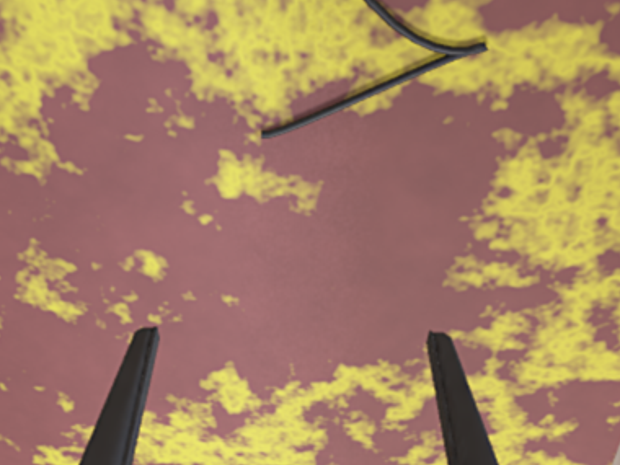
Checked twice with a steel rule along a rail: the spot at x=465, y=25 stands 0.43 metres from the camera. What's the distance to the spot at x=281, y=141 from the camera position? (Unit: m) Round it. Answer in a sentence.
The camera is 0.5 metres from the spot at x=281, y=141.
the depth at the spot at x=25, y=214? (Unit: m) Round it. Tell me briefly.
0.56 metres from the camera.
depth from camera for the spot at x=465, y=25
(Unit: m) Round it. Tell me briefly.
According to the information above, 0.43 metres.
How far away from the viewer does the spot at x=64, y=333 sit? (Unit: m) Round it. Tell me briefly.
0.65 metres.
